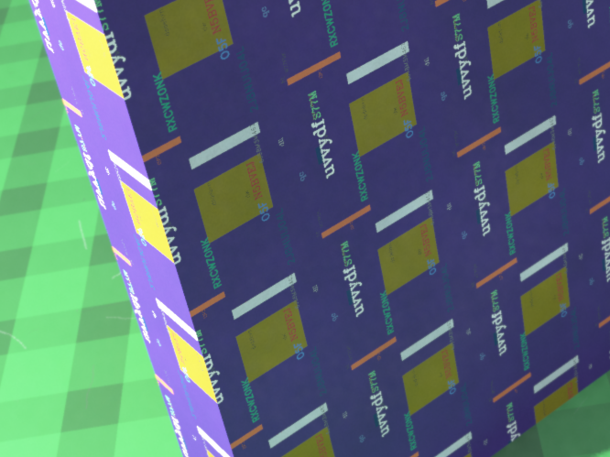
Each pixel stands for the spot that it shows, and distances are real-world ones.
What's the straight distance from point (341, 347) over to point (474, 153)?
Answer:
The straight-line distance between point (341, 347) and point (474, 153) is 81 mm.
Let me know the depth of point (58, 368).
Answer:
In camera coordinates, point (58, 368) has a depth of 645 mm.
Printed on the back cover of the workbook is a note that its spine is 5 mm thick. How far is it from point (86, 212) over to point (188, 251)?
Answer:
Measured point to point, point (86, 212) and point (188, 251) are 344 mm apart.
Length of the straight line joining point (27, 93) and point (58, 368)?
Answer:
The distance from point (27, 93) to point (58, 368) is 275 mm.
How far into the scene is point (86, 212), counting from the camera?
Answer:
Point (86, 212) is at a depth of 746 mm.
